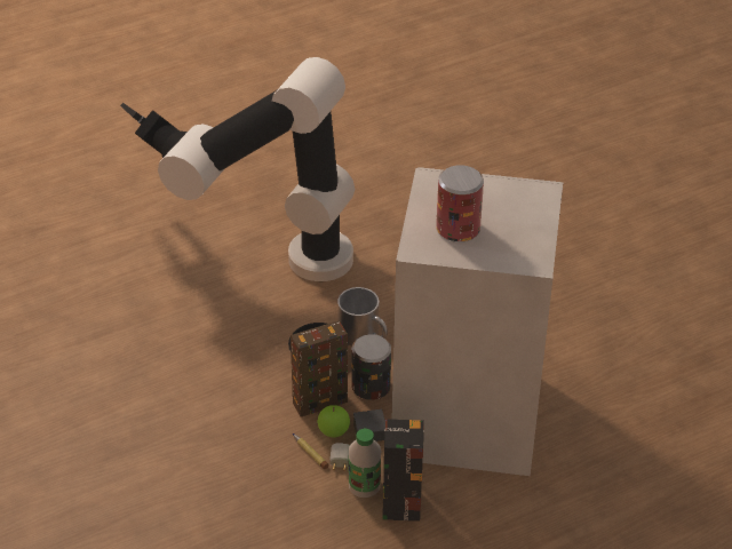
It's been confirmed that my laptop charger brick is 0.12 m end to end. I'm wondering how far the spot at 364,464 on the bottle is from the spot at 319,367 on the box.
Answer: 0.23 m
